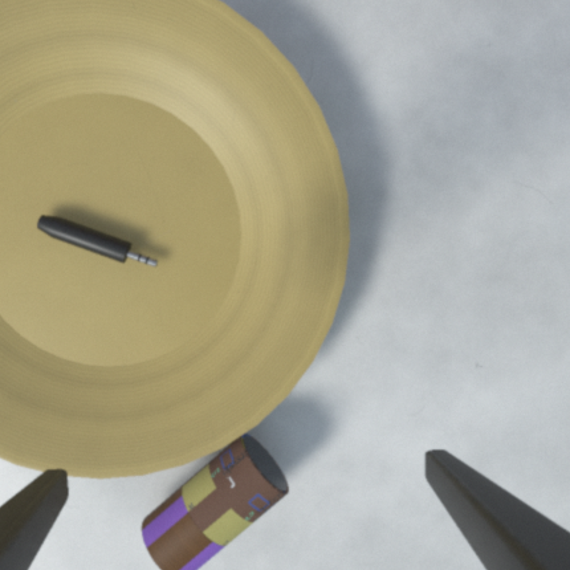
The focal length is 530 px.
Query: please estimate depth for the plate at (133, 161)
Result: Around 9 inches.
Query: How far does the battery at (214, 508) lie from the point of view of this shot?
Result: Around 8.8 inches.
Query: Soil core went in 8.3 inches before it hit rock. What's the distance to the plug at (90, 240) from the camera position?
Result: Around 8.8 inches.
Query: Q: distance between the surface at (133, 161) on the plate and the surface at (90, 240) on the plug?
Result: Around 1.6 inches.
